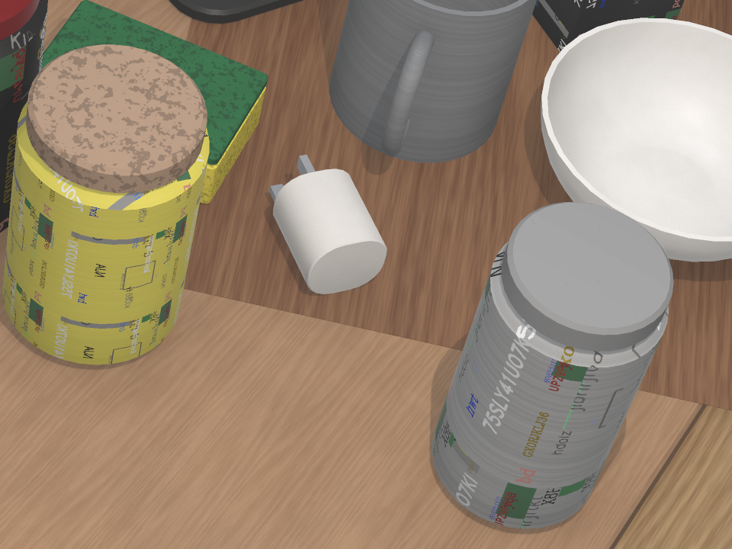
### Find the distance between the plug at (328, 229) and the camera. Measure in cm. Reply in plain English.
Somewhere near 106.1cm.

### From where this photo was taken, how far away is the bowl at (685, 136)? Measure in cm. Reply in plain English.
I'd say 118.8cm.

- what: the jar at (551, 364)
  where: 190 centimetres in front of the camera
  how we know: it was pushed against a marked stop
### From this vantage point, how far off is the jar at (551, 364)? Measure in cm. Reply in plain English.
According to the information above, 190cm.

